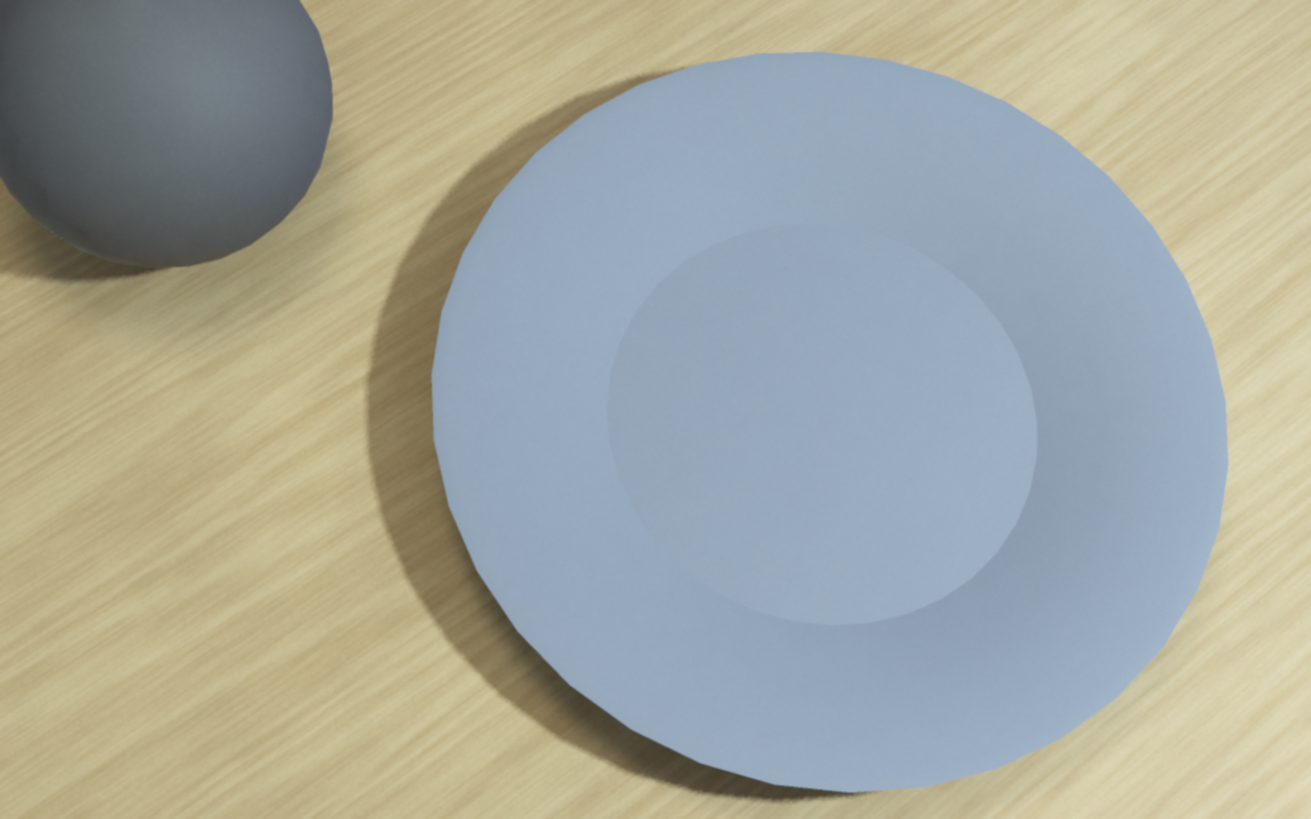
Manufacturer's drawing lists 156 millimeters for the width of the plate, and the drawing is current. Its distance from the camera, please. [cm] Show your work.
Real span = 15.6 cm, as given
Endpoints: (484, 216), (1174, 627)
Span in the image = √((1174 − 484)² + (627 − 216)²) = 803 px
Focal length ≈ 1700 px
Depth = focal length × real span ÷ span in the image = 1700 × 15.6 ÷ 803 = 33.0 cm
